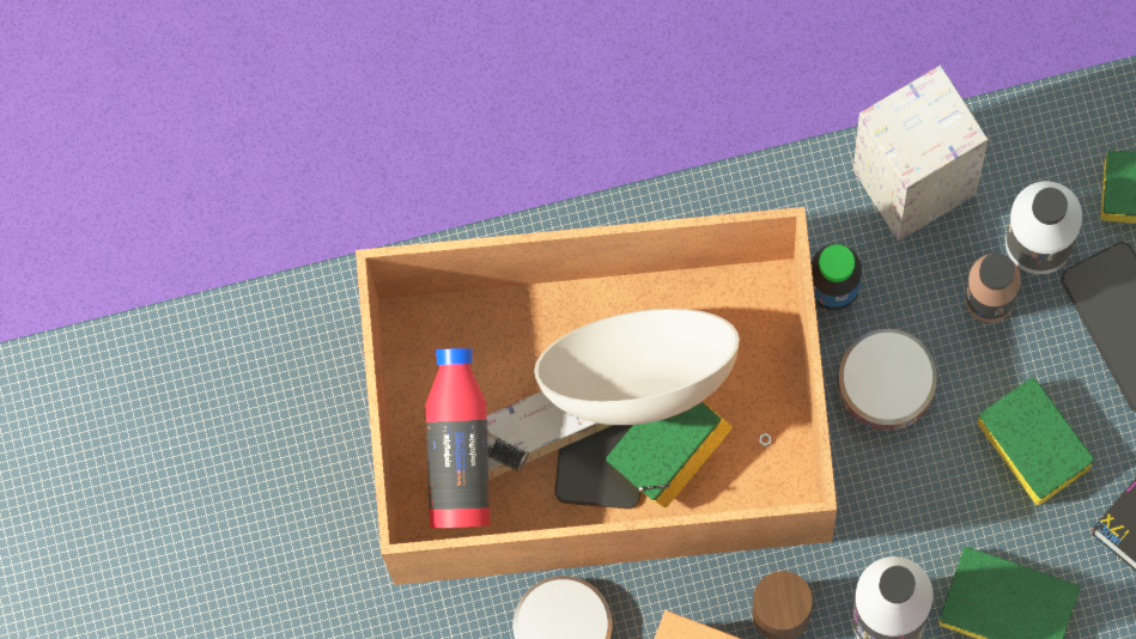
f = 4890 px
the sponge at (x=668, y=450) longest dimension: 0.09 m.
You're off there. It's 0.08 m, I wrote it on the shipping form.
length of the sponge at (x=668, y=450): 0.08 m.
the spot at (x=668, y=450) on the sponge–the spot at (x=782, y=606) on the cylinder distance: 0.15 m.
